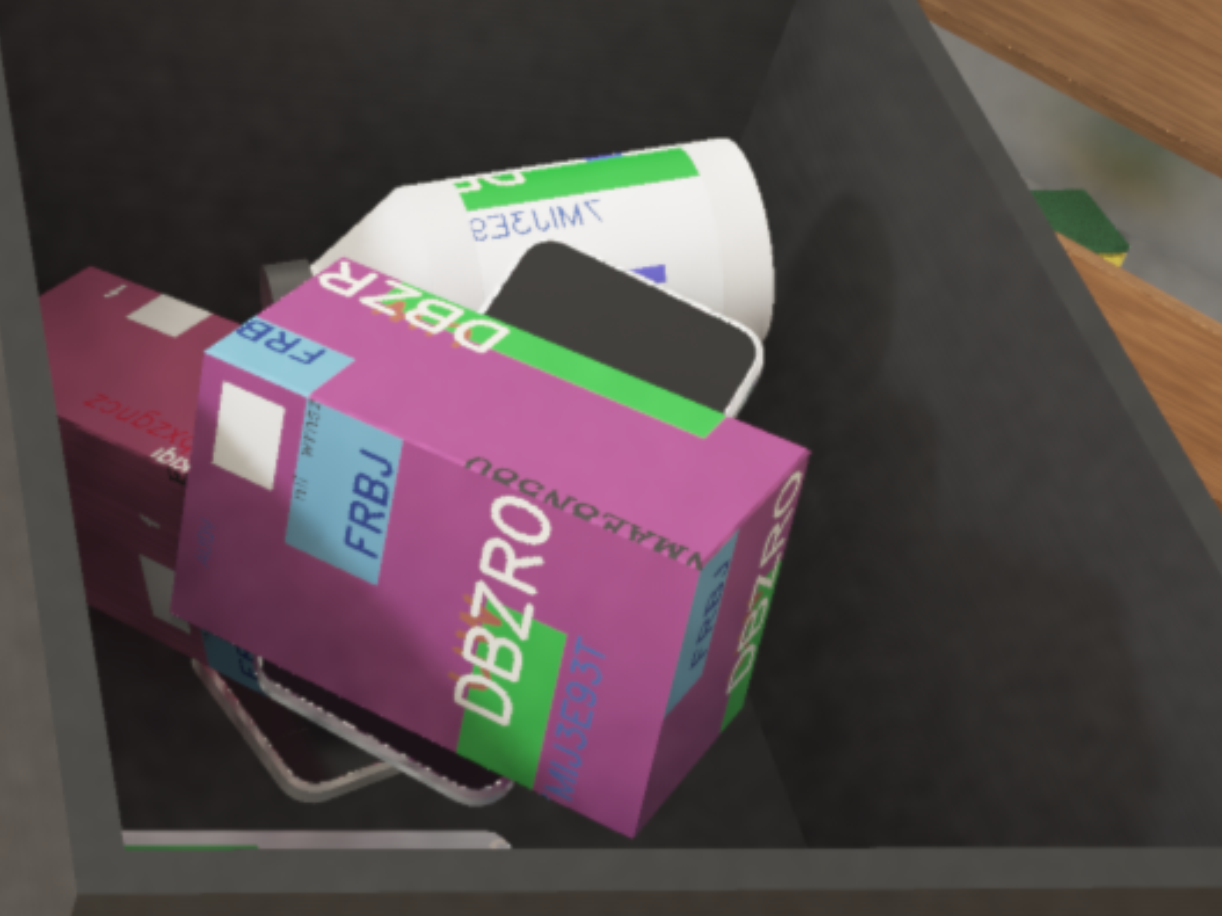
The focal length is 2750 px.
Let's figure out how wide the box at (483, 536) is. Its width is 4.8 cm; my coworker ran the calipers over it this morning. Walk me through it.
True span = 4.8 cm (your figure)
There's nothing to calculate: the width is 4.8 cm.
